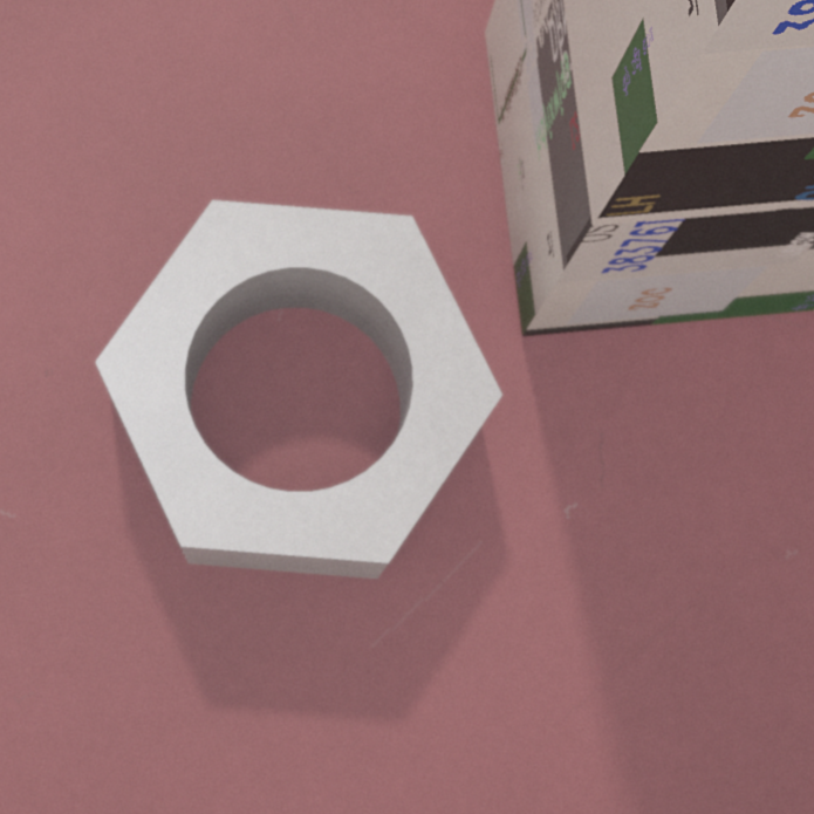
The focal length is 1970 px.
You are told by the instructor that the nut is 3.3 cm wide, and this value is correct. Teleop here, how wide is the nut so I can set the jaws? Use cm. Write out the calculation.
Actual span = 3.3 cm (given)
Answer: 3.3 cm
